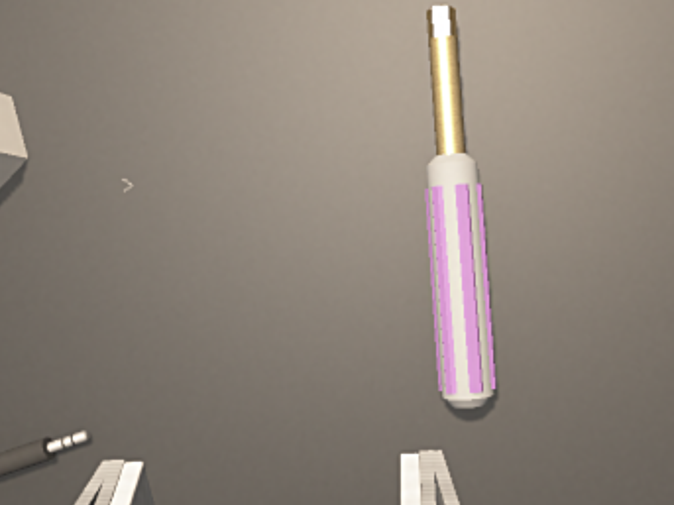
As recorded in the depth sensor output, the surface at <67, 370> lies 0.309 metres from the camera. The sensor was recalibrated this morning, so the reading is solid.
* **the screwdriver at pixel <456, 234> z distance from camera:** 0.268 metres
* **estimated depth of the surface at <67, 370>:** 0.309 metres
